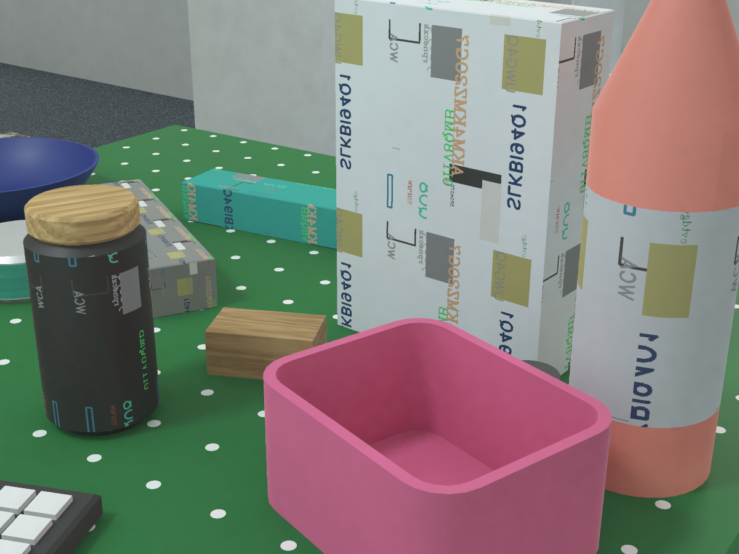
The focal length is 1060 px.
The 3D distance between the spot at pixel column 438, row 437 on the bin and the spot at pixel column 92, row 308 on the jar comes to 7.7 inches.
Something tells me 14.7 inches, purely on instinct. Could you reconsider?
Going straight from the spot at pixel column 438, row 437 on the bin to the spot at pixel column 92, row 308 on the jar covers 7.7 inches.
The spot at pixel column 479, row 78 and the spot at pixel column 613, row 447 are 8.3 inches apart.
